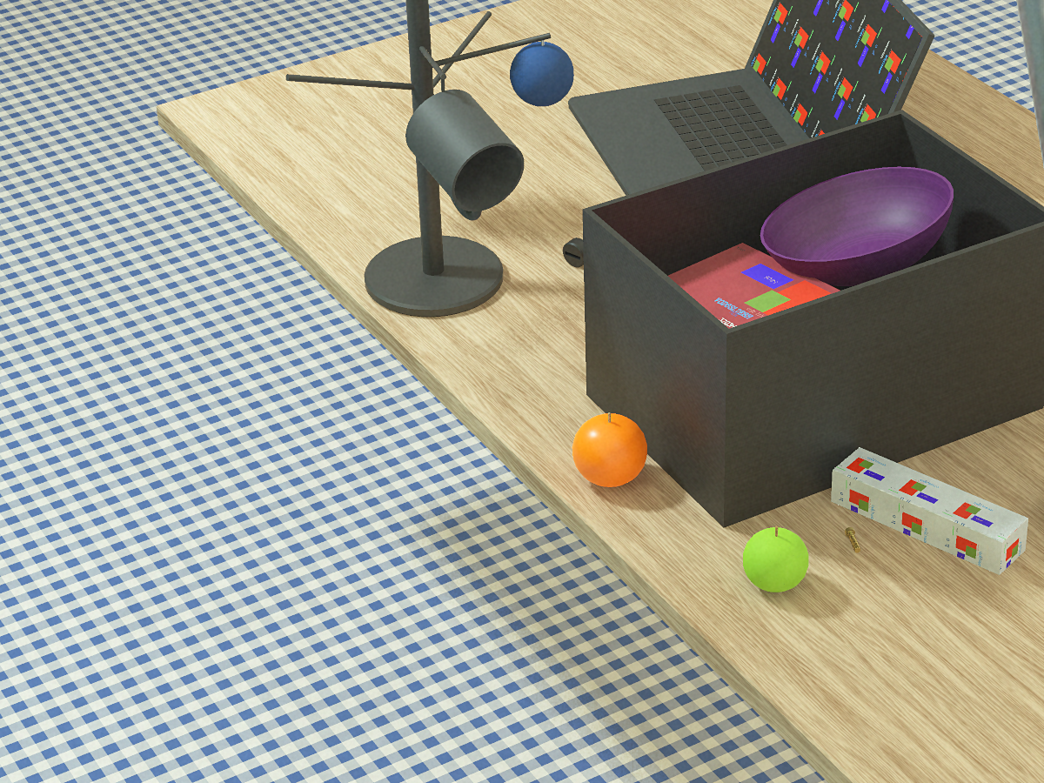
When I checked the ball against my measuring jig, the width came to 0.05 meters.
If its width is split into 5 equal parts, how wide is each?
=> 0.01 meters
